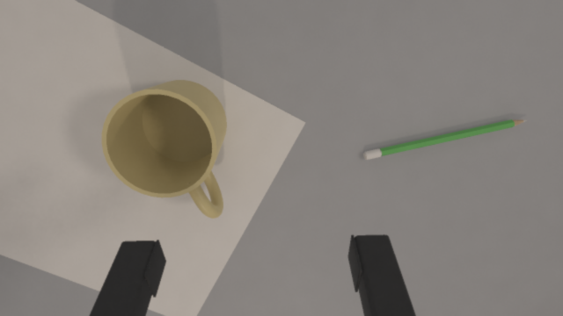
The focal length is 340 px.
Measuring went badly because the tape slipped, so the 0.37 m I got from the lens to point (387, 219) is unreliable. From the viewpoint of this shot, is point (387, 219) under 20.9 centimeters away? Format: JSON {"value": false}
